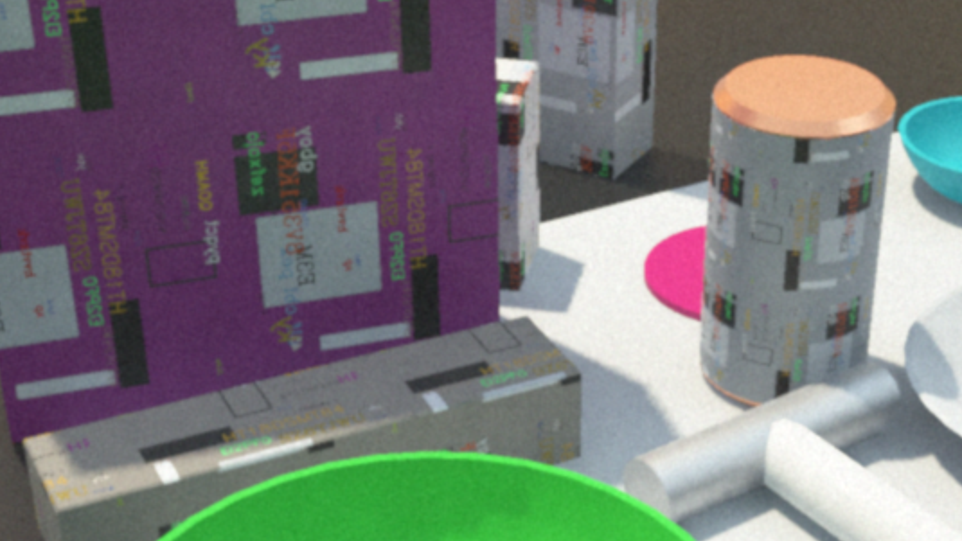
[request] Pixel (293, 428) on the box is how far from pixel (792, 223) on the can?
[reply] 19 cm
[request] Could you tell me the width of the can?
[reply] 6.3 cm
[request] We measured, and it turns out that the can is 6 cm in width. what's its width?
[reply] 6 cm
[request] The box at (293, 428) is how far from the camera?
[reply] 60.3 cm
